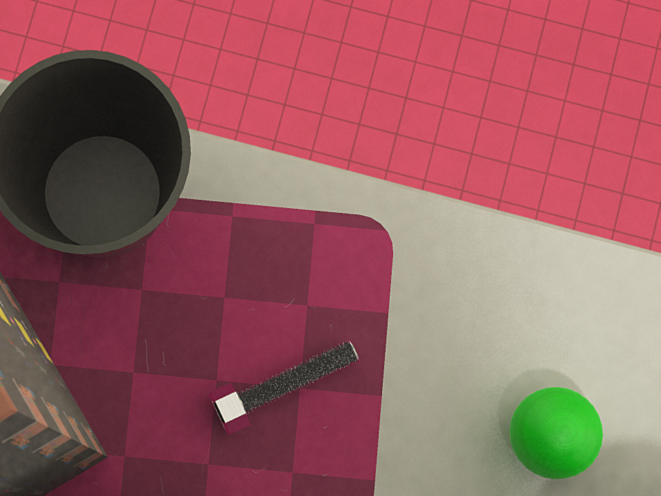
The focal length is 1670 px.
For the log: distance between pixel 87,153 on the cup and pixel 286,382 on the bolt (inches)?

approximately 4.8 inches

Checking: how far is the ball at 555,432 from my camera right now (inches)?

approximately 24.2 inches

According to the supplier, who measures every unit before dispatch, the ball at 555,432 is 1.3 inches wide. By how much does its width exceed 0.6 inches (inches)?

0.7 inches

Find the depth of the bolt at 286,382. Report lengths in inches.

approximately 24.6 inches

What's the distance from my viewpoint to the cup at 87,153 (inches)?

approximately 25.5 inches

